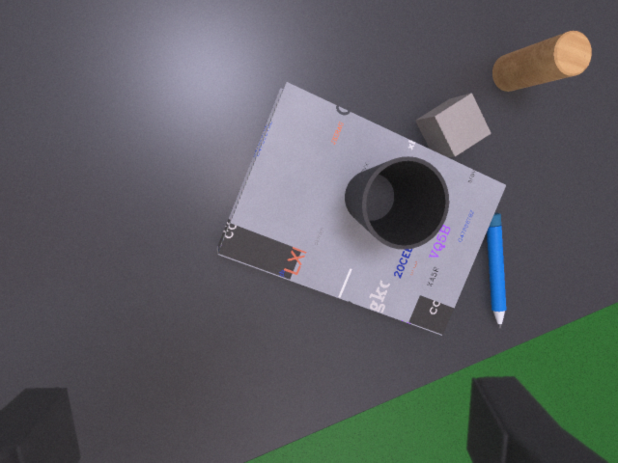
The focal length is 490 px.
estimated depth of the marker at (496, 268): 0.476 metres
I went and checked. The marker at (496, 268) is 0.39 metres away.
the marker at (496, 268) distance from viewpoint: 0.39 metres
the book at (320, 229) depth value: 0.338 metres
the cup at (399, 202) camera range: 0.336 metres
